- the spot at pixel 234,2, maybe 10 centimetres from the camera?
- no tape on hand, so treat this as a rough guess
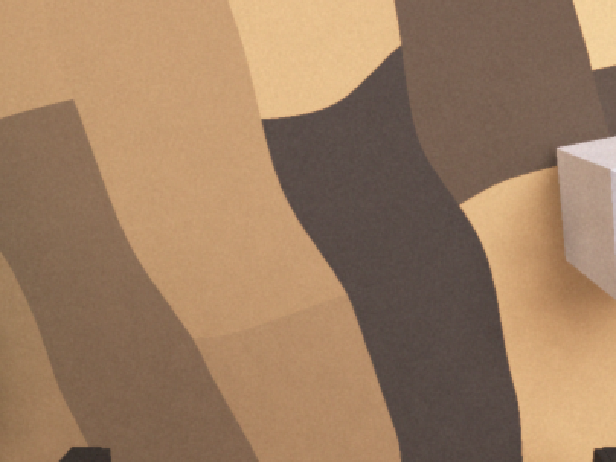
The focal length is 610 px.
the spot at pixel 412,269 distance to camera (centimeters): 14.3
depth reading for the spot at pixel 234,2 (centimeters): 12.6
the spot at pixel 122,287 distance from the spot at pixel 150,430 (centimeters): 3.8
